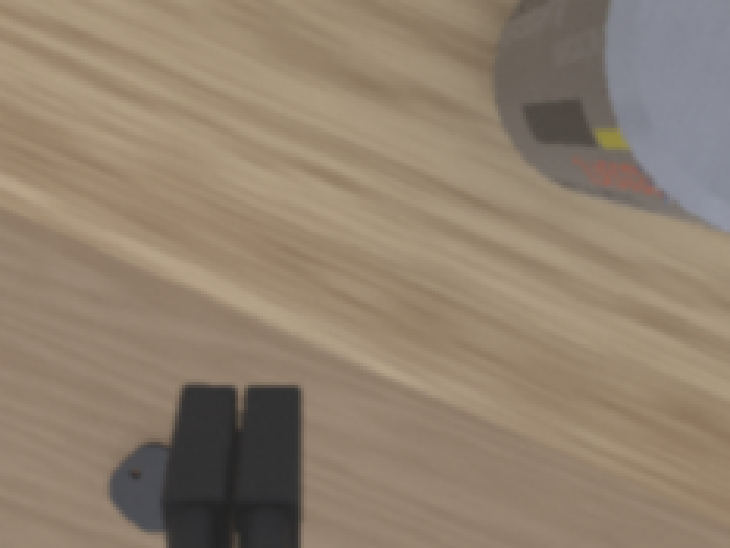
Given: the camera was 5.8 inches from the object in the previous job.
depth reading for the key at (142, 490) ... 11 inches
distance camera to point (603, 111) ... 6.6 inches
